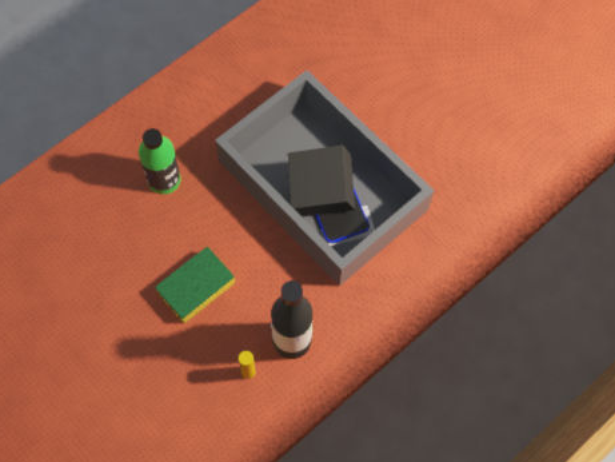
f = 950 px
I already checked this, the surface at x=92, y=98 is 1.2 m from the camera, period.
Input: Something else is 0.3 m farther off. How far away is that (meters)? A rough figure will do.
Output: It works out to 1.5 m.
